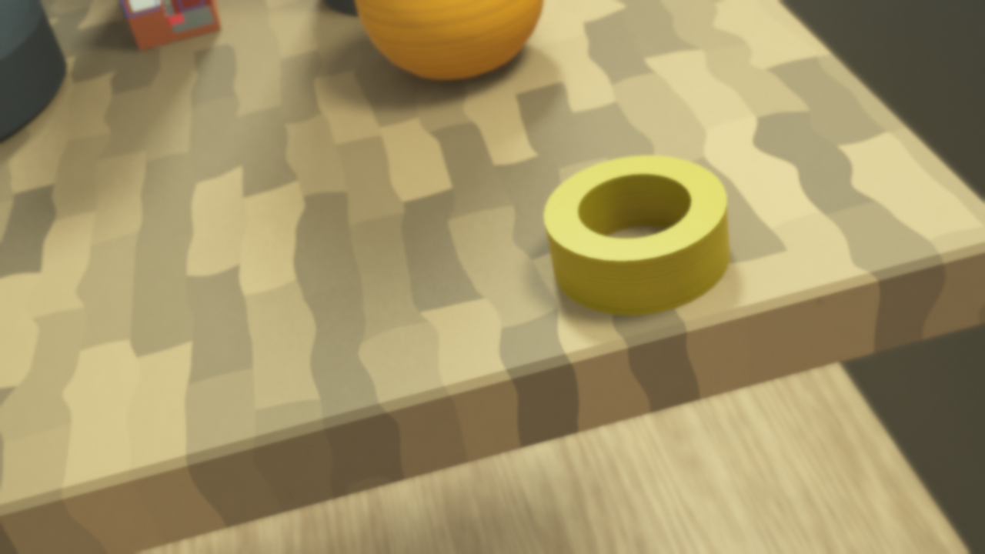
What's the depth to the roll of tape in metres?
about 0.315 meters
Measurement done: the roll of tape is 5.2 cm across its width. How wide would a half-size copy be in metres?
0.026 meters
